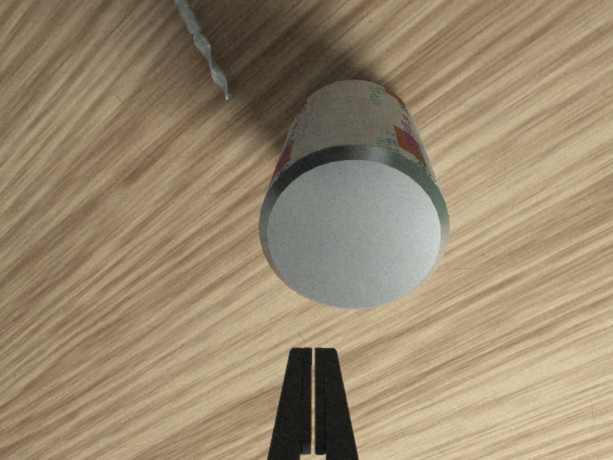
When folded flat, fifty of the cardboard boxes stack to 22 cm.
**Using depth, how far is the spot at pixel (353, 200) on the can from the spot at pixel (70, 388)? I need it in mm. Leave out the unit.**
352

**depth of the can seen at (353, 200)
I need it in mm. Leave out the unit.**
173

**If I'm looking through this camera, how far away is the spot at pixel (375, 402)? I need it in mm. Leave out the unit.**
384

